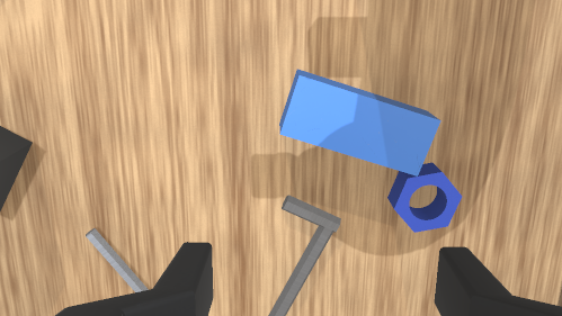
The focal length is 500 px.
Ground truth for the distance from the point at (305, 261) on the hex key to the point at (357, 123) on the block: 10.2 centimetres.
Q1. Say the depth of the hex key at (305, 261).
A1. 32.8 centimetres

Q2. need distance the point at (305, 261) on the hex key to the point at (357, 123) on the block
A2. 10.2 centimetres

